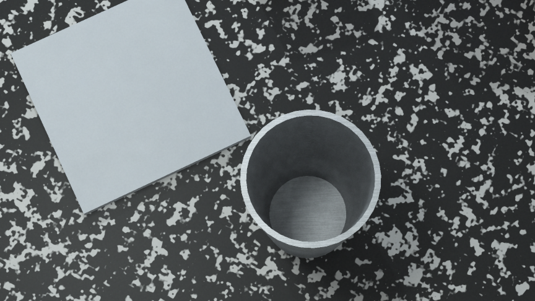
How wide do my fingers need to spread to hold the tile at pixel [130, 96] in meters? 0.103 meters
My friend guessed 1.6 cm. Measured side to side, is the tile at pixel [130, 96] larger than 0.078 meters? Yes
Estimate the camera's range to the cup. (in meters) 0.881 meters
